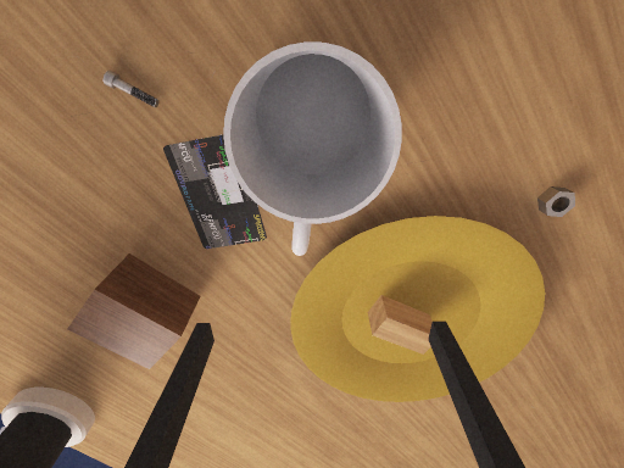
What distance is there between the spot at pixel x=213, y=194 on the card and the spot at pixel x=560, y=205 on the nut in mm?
259
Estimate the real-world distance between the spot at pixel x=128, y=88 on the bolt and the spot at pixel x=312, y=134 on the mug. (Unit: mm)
118
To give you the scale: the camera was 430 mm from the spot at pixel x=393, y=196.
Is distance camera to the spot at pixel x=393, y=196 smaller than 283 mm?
no
